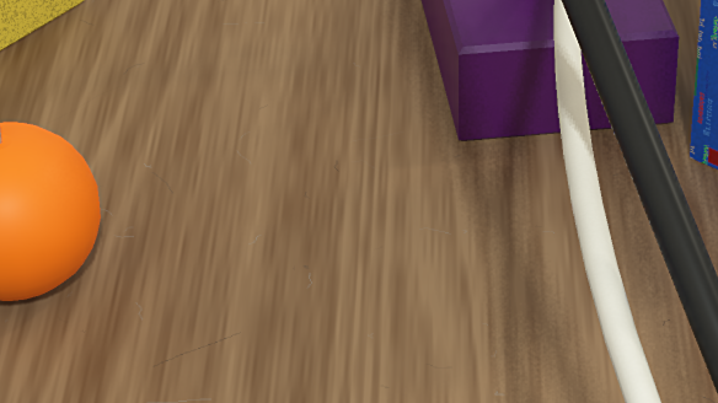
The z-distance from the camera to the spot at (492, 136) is 0.808 m.
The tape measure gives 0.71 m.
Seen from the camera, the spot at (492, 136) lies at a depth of 0.71 m.
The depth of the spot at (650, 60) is 0.699 m.
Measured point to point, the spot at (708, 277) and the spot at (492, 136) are 0.305 m apart.
